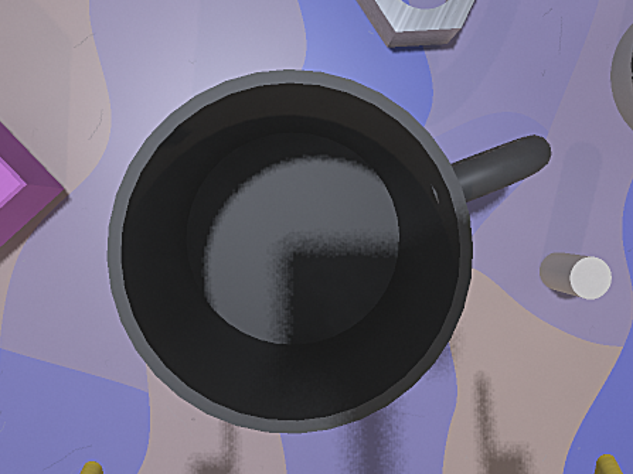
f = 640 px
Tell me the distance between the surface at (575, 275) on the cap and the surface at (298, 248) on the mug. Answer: 96 millimeters
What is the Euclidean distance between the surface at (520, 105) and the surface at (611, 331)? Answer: 92 millimeters
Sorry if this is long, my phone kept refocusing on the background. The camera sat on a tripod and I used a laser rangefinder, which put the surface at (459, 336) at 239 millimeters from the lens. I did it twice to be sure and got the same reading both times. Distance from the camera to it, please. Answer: 239 millimeters
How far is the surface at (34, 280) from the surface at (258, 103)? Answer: 120 millimeters
